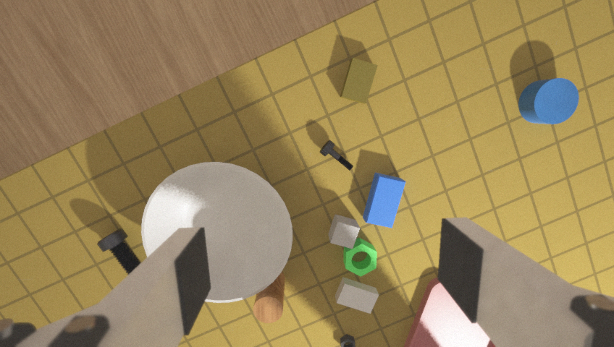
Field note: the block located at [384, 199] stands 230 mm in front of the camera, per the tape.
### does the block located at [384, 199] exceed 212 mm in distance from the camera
Yes

